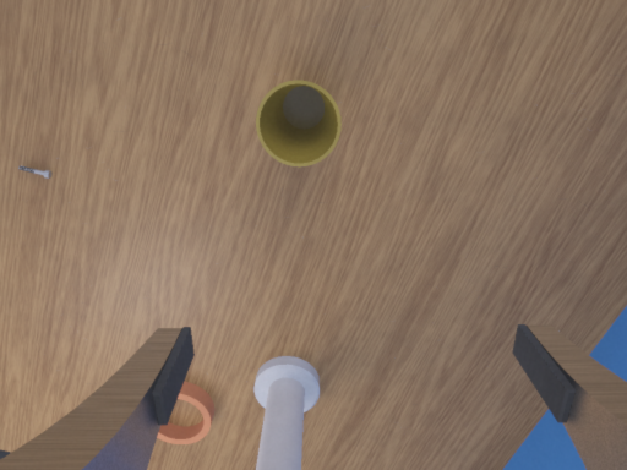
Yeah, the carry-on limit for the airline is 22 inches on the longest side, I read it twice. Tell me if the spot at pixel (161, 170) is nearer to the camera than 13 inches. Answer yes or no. no
